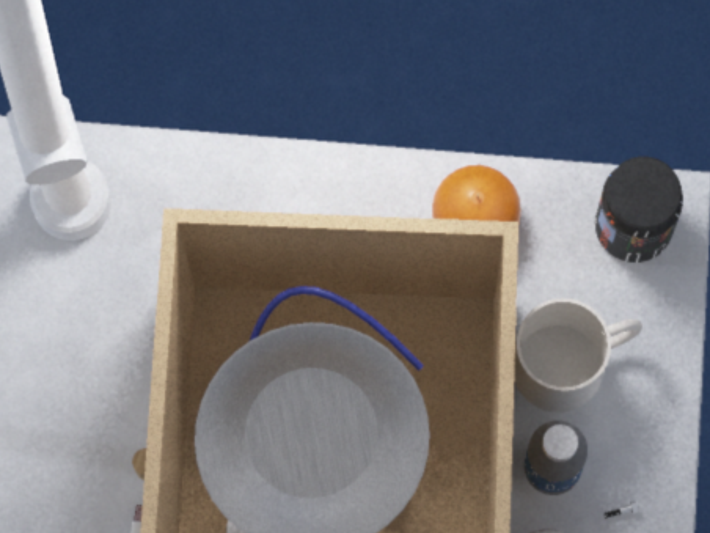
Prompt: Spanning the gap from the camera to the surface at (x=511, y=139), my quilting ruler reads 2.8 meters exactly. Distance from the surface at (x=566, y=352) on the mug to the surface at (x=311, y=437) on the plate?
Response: 0.24 meters

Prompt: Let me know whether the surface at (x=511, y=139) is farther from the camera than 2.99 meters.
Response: no

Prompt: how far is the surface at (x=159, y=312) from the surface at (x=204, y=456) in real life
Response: 0.11 meters

